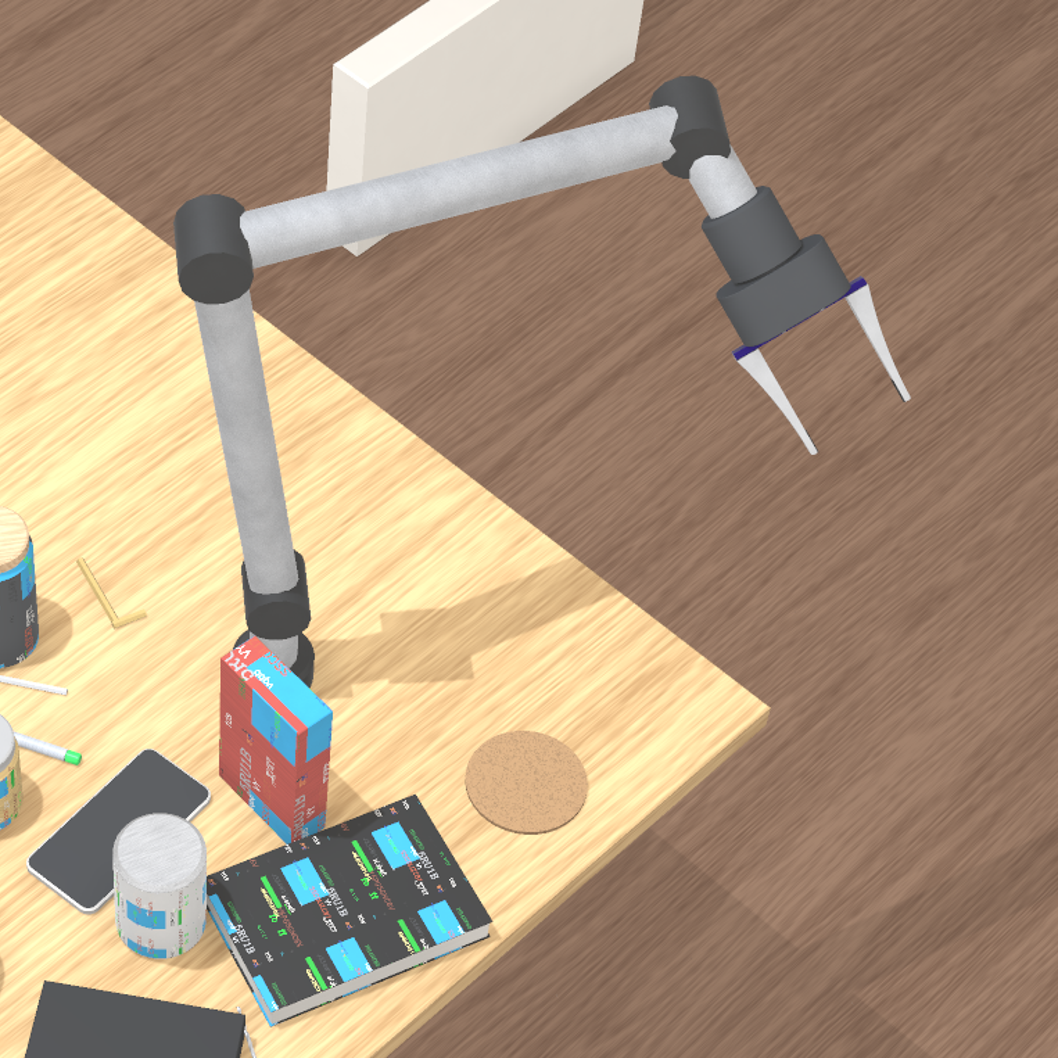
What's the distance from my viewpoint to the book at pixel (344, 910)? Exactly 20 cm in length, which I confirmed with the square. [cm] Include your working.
True span = 20.0 cm (from the question)
Opposite edges: (231, 954), (455, 862)
Span in the image = √((455 - 231)² + (954 - 862)²) = 242 px
Focal length ≈ 2910 px
Distance from the camera = focal length × true span / span in the image = 2910 × 20.0 / 242 = 240.5 cm
